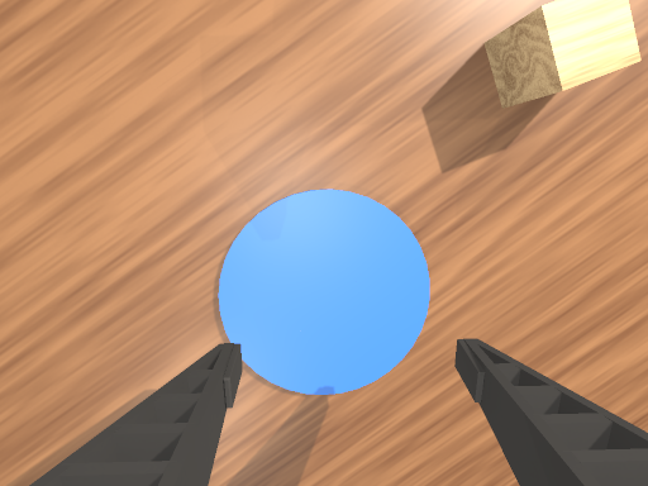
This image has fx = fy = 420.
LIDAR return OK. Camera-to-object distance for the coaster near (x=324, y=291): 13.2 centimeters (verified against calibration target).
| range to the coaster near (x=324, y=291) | 13.2 centimeters |
